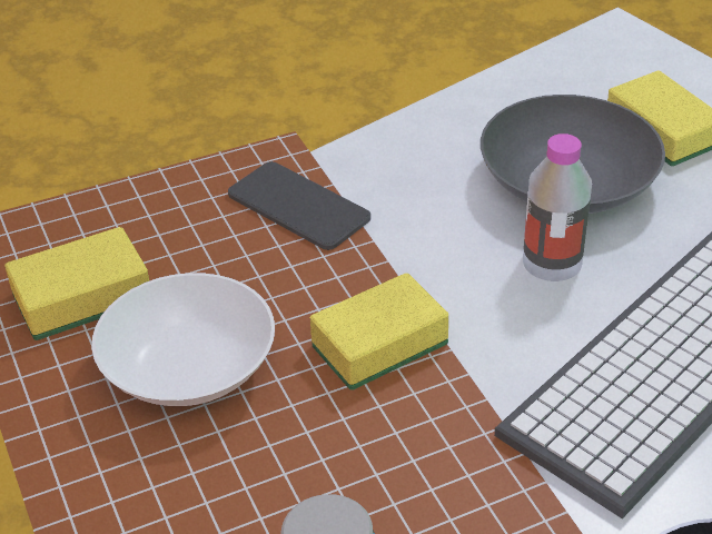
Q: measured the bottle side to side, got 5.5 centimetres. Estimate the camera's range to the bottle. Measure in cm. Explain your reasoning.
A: Physical size ≈ 5.5 cm (given)
Endpoints: (528, 204), (587, 210)
Size in pixels = √((587 − 528)² + (210 − 204)²) = 59 px
Focal length ≈ 1270 px
Distance from the camera = focal length × physical size ÷ size in pixels = 1270 × 5.5 ÷ 59 = 118.4 cm
